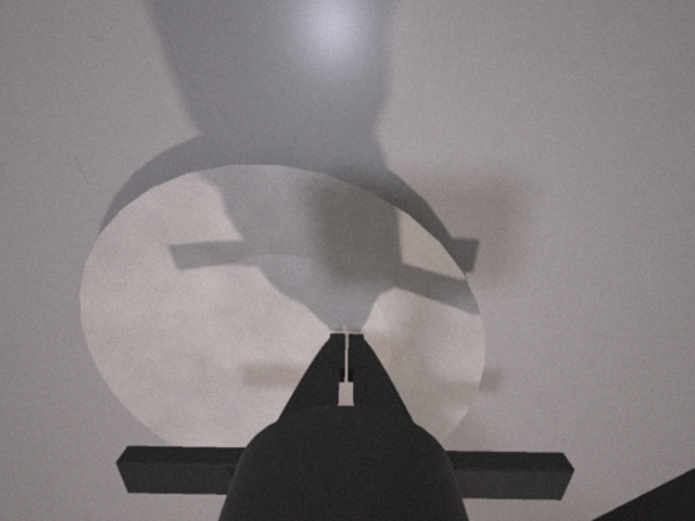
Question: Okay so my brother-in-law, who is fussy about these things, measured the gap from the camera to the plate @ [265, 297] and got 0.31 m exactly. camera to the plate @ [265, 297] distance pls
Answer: 0.31 m

